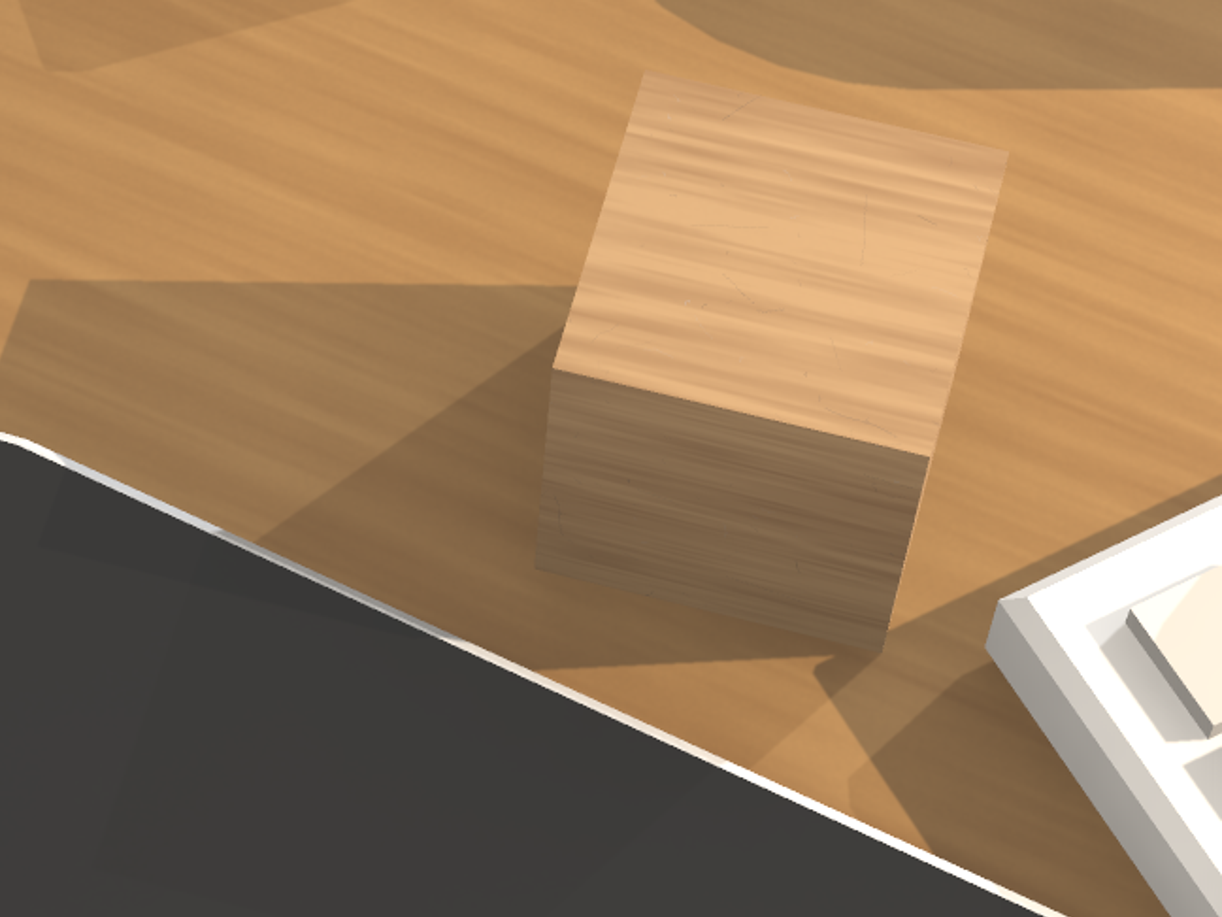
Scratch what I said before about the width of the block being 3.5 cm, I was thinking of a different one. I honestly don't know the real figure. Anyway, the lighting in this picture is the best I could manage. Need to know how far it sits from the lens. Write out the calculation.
Actual size ~ 4.0 cm
Endpoints: (570, 310), (946, 403)
Apparent size = sqrt((946 - 570)**2 + (403 - 310)**2) = 387 px
Focal length ~ 4100 px
Distance from the camera = focal length * actual size / apparent size = 4100 * 4.0 / 387 = 42.4 cm
